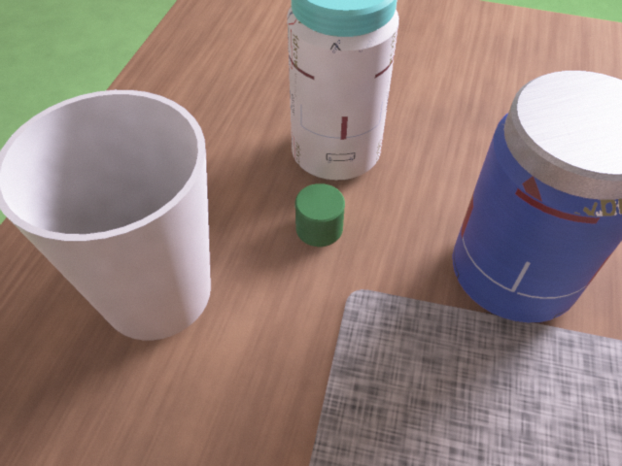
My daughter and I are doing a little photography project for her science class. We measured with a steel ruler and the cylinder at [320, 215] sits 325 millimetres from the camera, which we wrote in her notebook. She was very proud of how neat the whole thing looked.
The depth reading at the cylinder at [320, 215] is 325 millimetres.
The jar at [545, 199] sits 235 millimetres from the camera.
